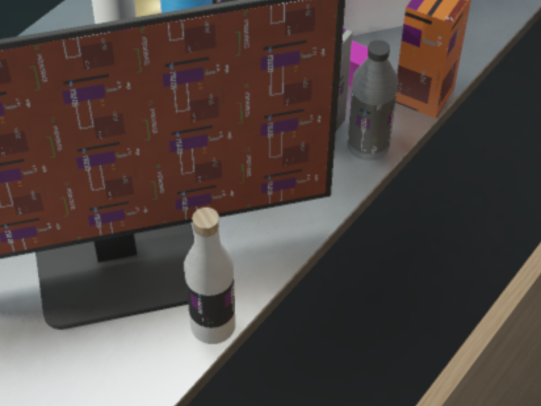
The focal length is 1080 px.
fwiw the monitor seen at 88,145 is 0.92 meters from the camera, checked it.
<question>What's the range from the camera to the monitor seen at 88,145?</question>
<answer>0.92 meters</answer>
